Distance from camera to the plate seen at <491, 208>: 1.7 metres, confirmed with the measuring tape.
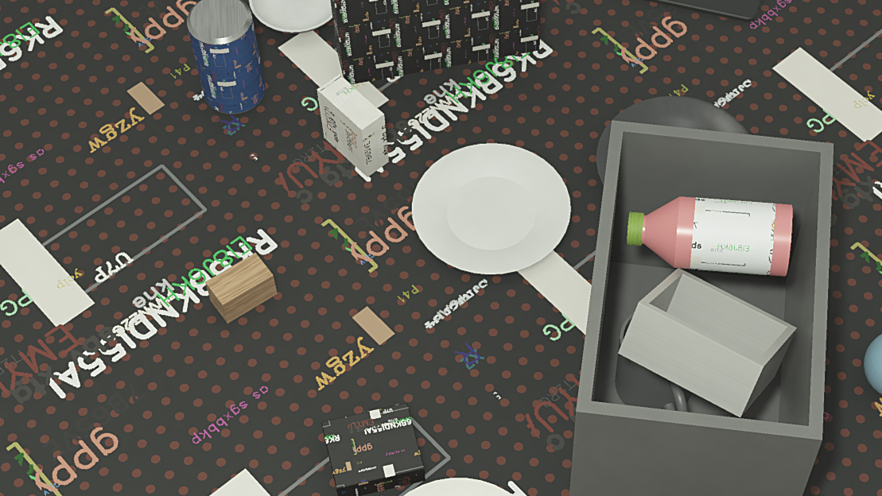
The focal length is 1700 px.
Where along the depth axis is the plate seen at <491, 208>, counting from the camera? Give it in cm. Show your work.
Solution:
Depth ≈ 170.0 cm (as stated)
Answer: 170.0 cm
